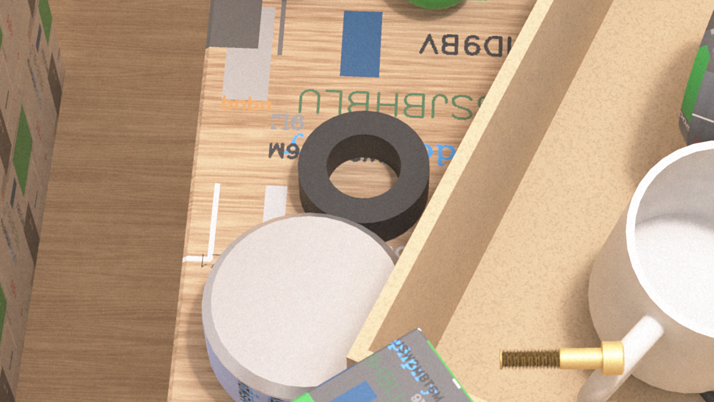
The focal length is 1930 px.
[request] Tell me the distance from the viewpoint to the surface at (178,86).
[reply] That's 1.91 m.
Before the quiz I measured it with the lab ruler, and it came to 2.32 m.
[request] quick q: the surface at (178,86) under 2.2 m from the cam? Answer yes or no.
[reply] no
